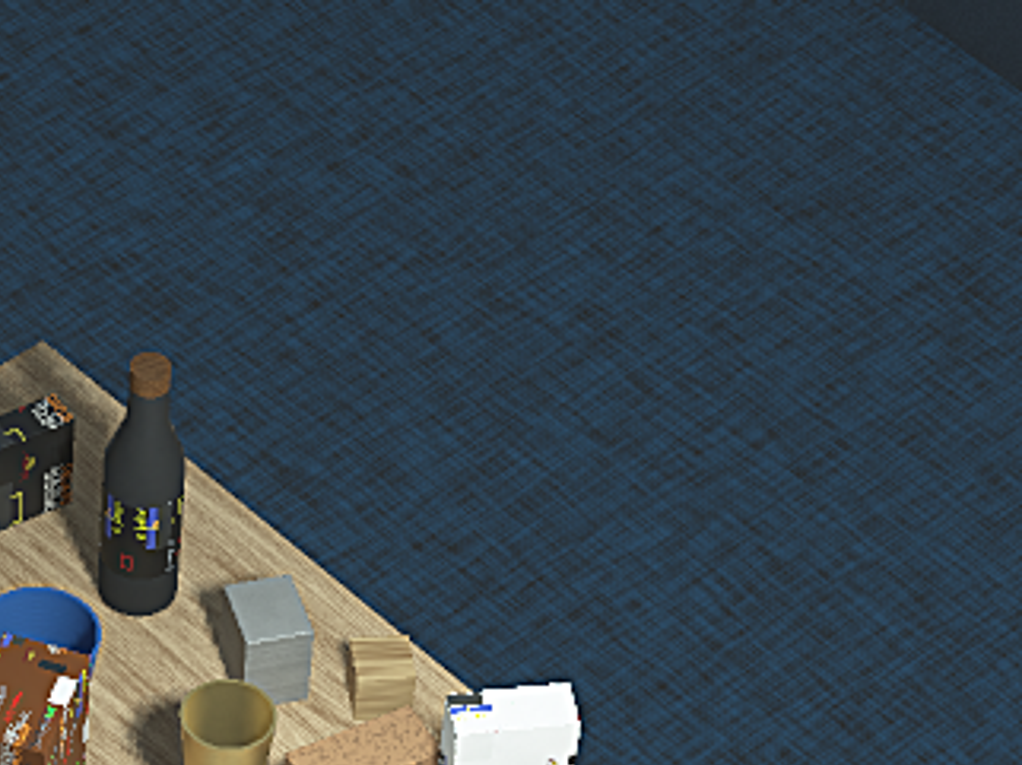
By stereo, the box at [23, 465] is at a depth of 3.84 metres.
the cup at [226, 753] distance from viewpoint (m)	3.65
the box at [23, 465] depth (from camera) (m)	3.84
